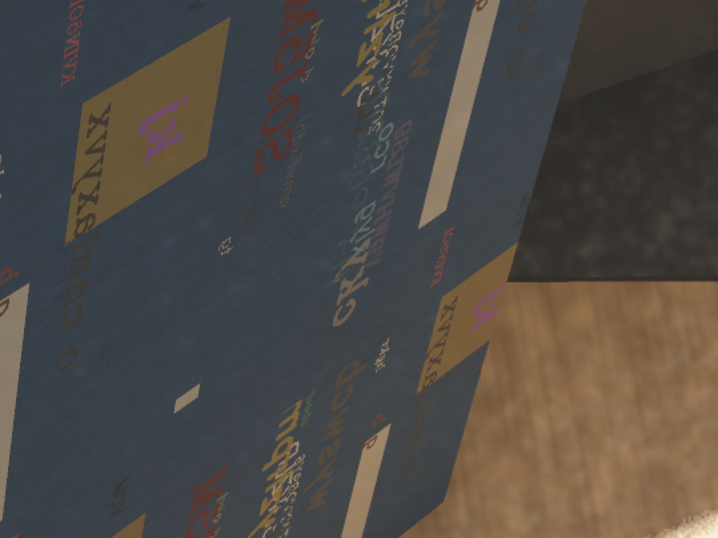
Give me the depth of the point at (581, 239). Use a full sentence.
The camera depth at the point at (581, 239) is 29 in.

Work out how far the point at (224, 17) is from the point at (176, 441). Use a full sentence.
As the crow flies, the point at (224, 17) to the point at (176, 441) is 4 in.

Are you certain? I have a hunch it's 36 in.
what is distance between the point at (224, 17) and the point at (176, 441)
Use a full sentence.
The straight-line distance between the point at (224, 17) and the point at (176, 441) is 4 in.

